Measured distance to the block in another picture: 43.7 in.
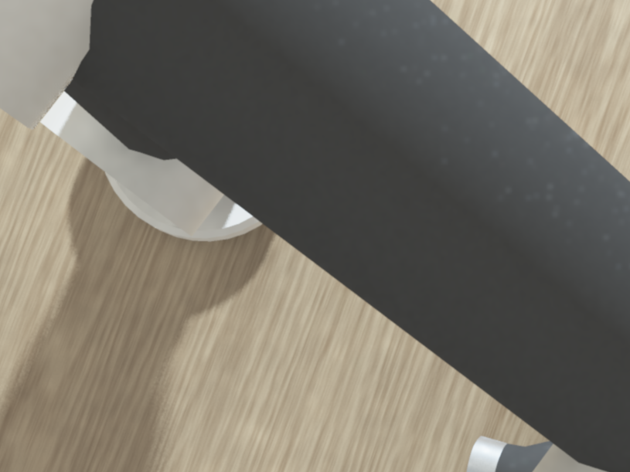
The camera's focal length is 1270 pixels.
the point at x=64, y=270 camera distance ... 30.7 in
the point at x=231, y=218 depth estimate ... 29.3 in
